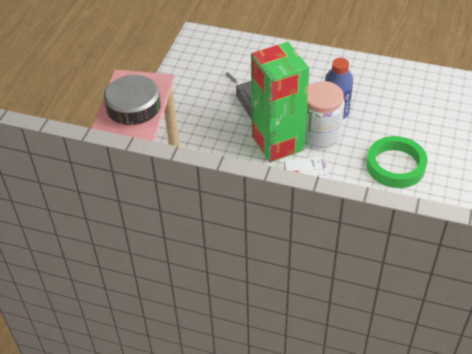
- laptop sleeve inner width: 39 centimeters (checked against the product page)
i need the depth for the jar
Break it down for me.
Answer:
Physical span: about 6.3 cm
Opposite edges: (306, 113), (342, 115)
Apparent span = sqrt((342 - 306)^2 + (115 - 113)^2) = 36 px
Focal length: about 760 px
Distance from the camera = focal length * physical span / apparent span = 760 * 6.3 / 36 = 133.0 cm
